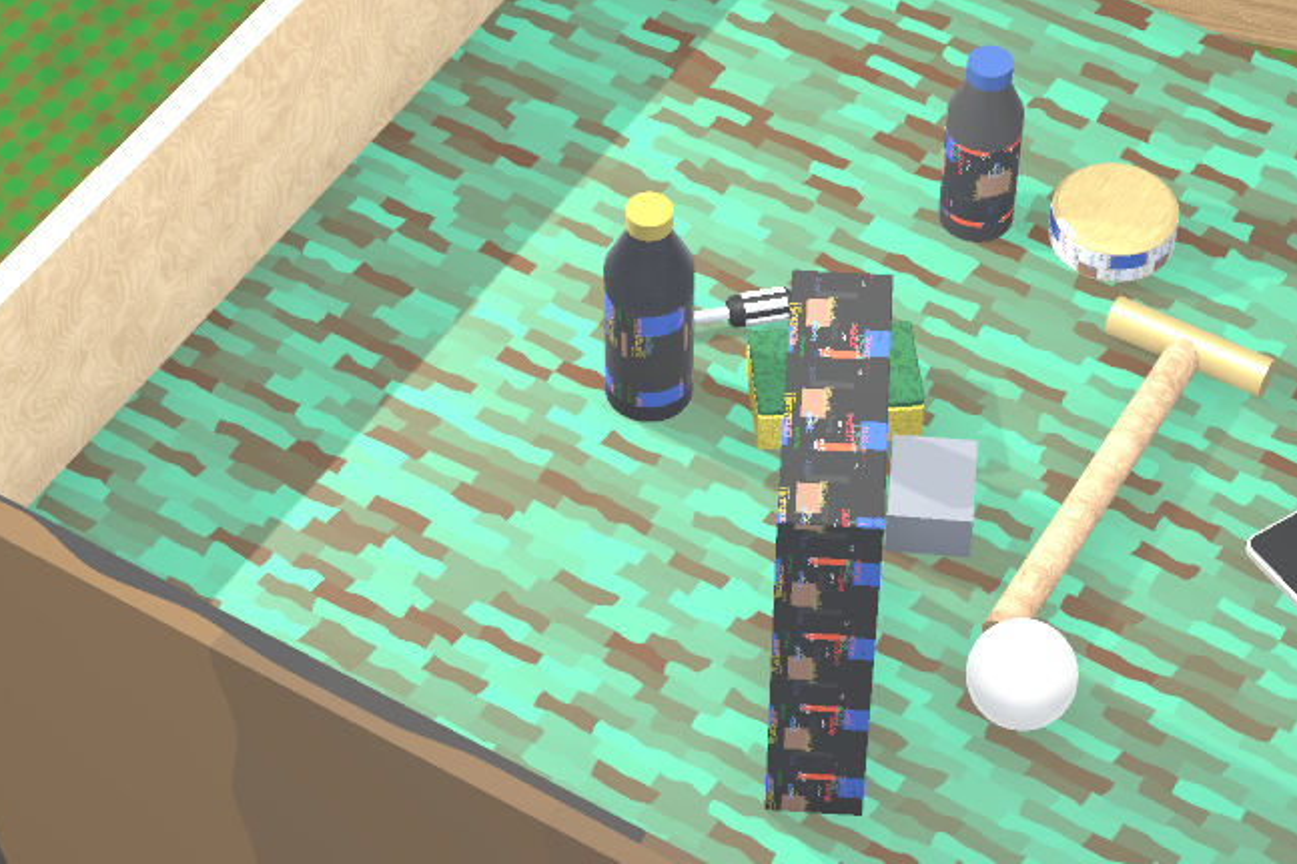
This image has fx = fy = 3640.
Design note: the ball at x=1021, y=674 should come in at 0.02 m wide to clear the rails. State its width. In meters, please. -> Roughly 0.06 m
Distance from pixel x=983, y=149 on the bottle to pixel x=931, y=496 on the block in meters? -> Roughly 0.26 m
